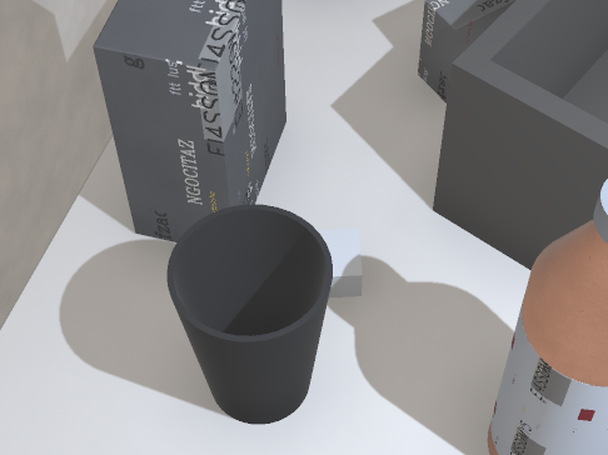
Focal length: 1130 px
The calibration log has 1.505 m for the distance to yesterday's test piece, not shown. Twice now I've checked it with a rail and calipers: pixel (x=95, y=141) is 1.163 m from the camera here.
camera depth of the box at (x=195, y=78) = 0.541 m
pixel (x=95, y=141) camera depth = 1.163 m
